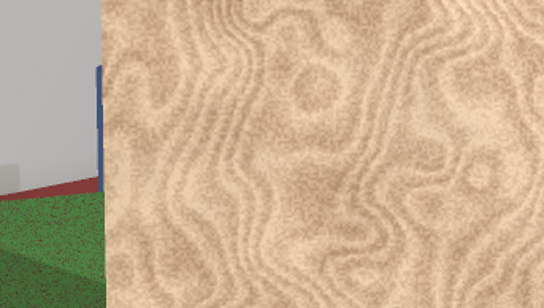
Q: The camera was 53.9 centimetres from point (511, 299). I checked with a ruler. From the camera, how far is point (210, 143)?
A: 51.3 centimetres
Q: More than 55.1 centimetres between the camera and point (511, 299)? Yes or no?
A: no
